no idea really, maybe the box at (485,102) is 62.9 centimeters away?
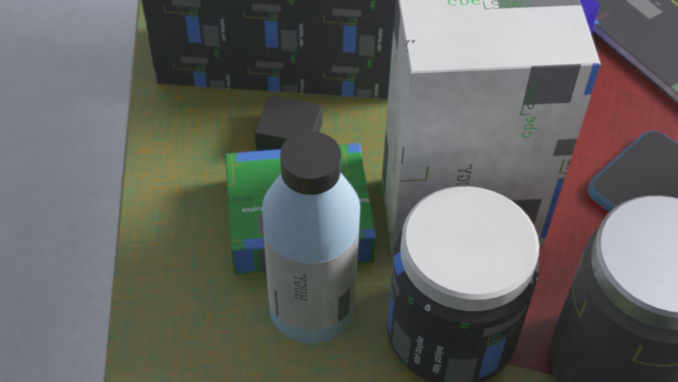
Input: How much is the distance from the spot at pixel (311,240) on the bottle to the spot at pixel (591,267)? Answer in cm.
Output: 14.1 centimeters
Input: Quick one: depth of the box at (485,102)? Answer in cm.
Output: 52.1 centimeters
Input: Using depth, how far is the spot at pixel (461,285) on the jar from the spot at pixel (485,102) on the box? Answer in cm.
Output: 9.6 centimeters
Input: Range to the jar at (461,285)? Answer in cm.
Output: 50.1 centimeters
